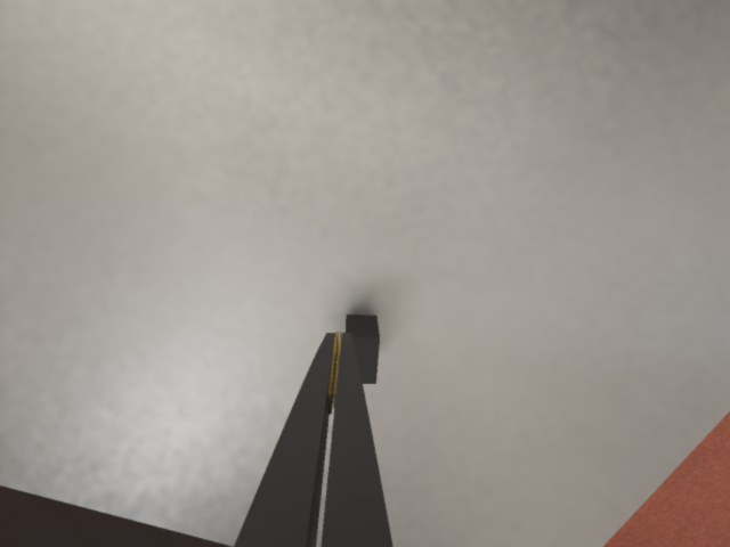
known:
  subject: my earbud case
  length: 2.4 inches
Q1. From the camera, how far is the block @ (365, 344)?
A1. Around 9.4 inches.

